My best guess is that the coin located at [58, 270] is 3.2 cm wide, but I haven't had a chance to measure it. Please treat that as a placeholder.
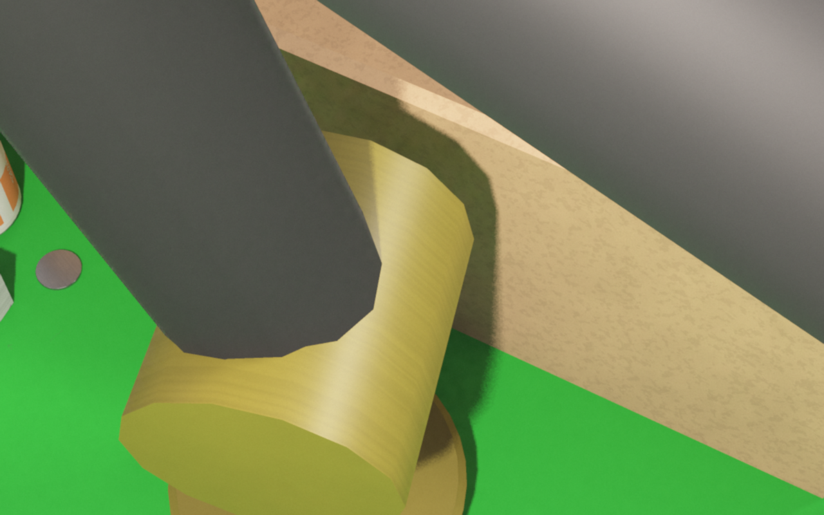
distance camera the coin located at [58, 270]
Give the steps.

True span ≈ 2.4 cm
Endpoints: (35, 270), (81, 270)
Span in the image = 81 − 35 = 46 px
Focal length ≈ 1350 px
Distance from the camera = focal length × true span ÷ span in the image = 1350 × 2.4 ÷ 46 = 70.4 cm
